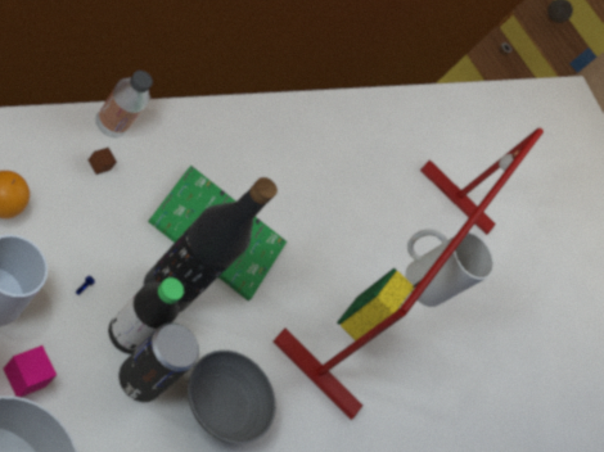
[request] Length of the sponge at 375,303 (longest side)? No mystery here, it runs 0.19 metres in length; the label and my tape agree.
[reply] 0.19 metres
